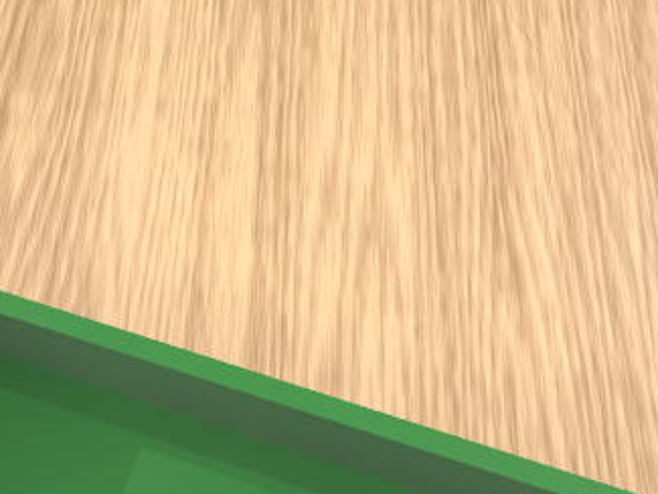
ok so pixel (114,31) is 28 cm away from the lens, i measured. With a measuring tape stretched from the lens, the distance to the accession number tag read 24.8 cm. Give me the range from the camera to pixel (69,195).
Roughly 25.2 cm.
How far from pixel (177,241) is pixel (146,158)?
Roughly 3.2 cm.
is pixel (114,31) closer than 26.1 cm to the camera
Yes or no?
No.
